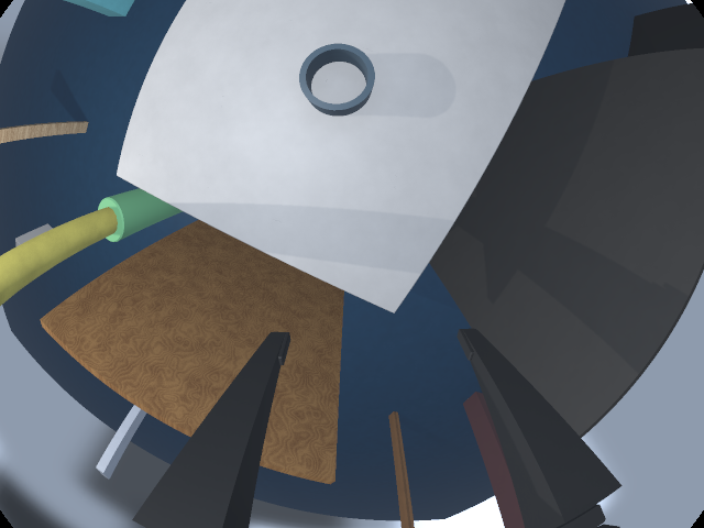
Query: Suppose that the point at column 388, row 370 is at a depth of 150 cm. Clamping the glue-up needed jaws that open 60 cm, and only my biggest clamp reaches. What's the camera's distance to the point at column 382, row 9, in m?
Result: Approximately 0.26 m
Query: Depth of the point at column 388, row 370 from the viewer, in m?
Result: 1.5 m
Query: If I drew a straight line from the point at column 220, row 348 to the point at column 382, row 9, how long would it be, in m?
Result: Approximately 0.655 m
